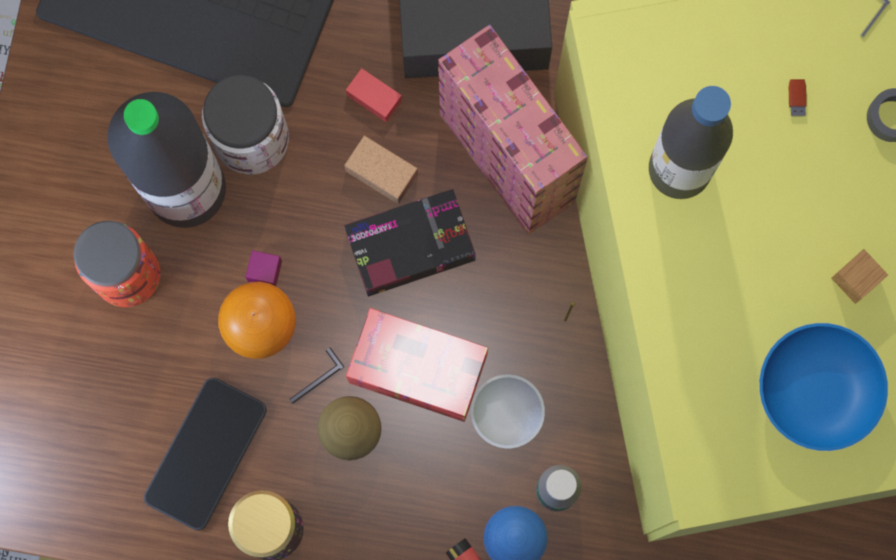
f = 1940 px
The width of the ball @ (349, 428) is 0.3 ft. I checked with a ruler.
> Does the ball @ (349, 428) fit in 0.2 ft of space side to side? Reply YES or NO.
NO
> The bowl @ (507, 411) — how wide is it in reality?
0.4 ft wide.
